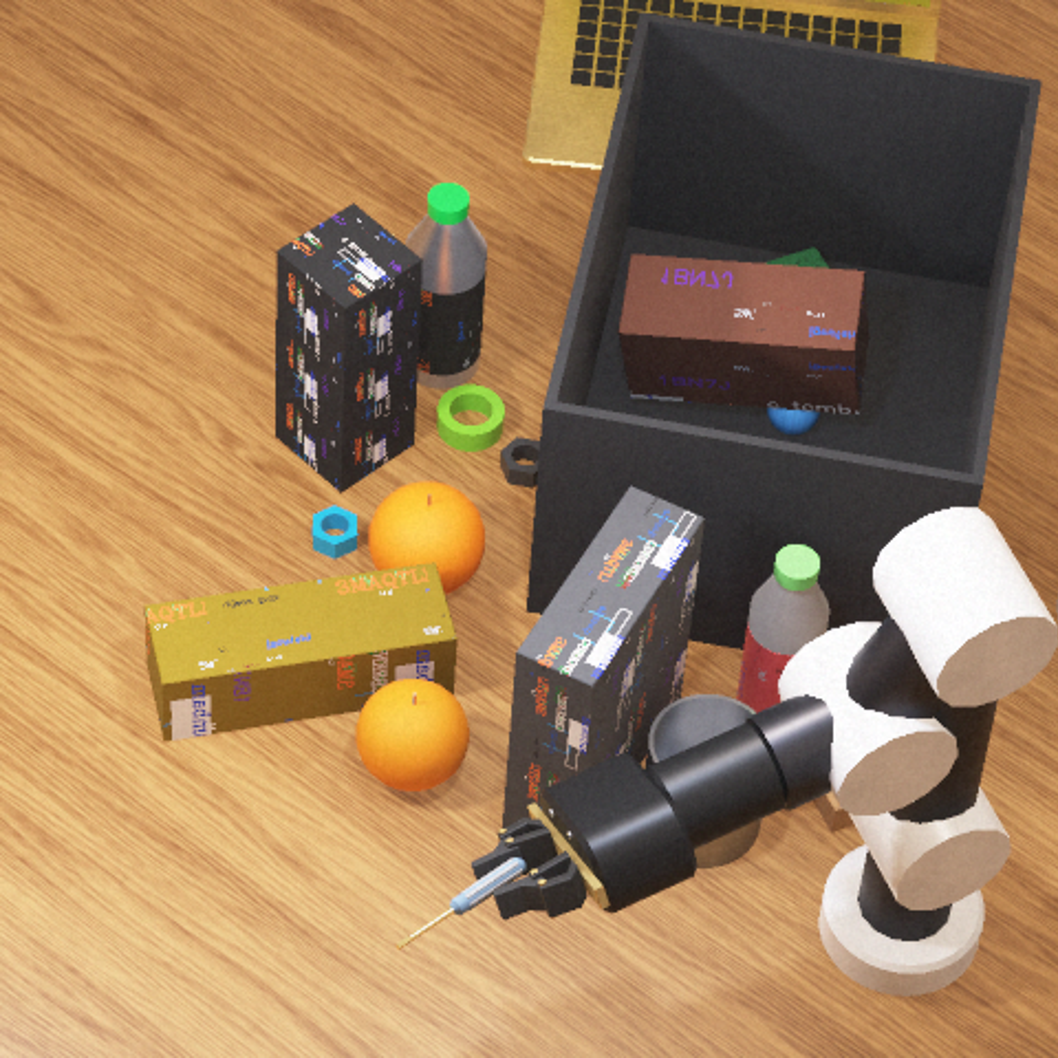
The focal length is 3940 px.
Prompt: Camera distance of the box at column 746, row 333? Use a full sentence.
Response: Measured from the camera, the box at column 746, row 333 is 2.83 meters away.

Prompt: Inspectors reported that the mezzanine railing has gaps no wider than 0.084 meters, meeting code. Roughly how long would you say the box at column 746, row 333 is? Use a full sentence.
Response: The true length of the box at column 746, row 333, not its pixel size, is 0.18 meters.

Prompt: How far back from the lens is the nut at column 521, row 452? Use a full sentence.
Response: The camera is separated from the nut at column 521, row 452 by 2.9 meters.

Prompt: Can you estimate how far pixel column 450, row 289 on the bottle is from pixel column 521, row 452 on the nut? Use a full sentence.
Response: The vector from pixel column 521, row 452 on the nut to pixel column 450, row 289 on the bottle has a length of 0.13 meters.

